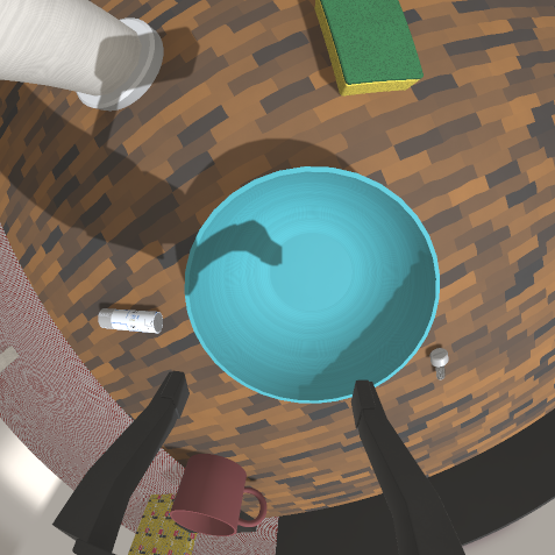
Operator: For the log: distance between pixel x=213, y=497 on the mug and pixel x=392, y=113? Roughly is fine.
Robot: Approximately 45 centimetres.
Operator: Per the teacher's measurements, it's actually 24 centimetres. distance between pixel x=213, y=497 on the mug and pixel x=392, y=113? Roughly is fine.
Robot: 24 centimetres.
